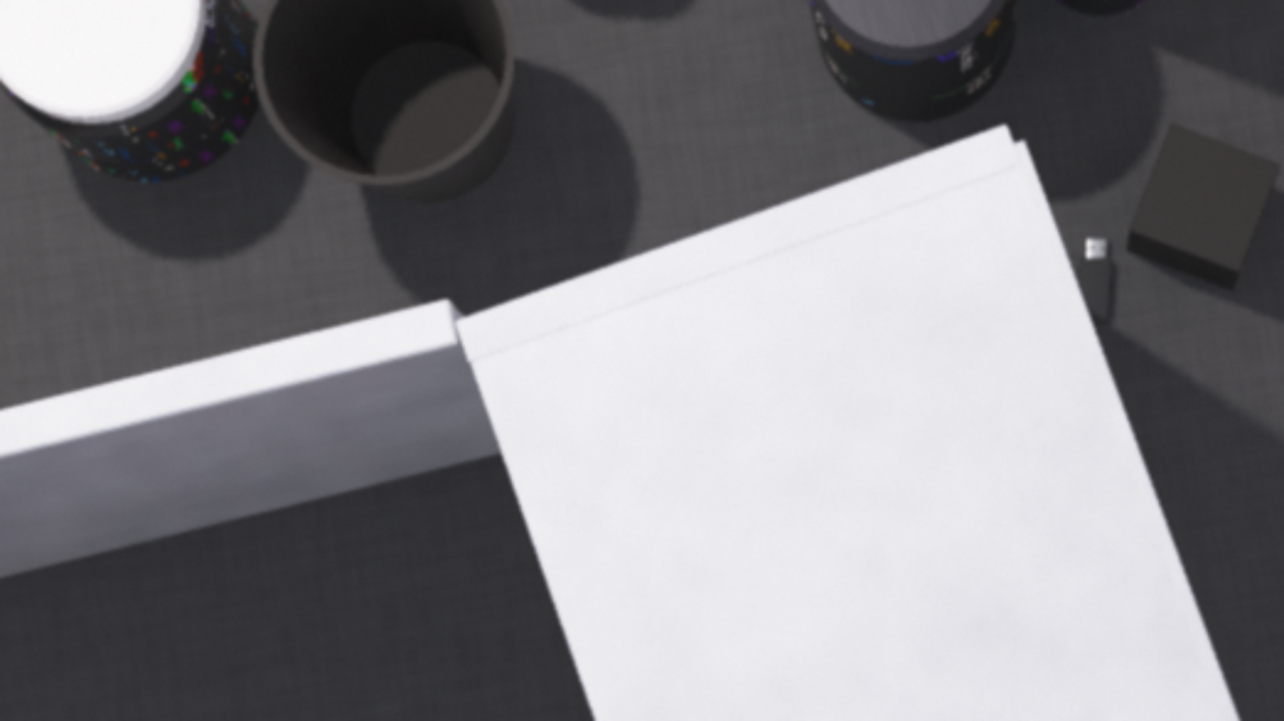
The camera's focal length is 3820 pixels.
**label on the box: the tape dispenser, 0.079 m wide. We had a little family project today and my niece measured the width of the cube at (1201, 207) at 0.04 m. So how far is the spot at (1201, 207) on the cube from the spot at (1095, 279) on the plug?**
Taking depth into account, the spot at (1201, 207) on the cube and the spot at (1095, 279) on the plug are 0.05 m apart.

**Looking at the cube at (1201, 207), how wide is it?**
The width across the cube at (1201, 207) works out to 0.04 m.

